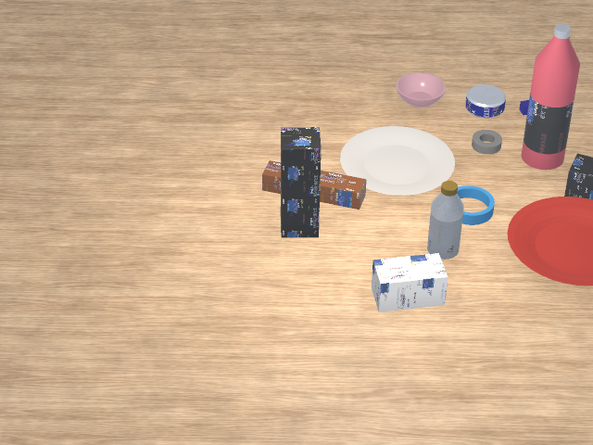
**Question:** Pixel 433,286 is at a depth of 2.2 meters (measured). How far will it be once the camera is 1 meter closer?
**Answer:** 1.2 meters

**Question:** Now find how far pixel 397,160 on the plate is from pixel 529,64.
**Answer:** 0.45 meters

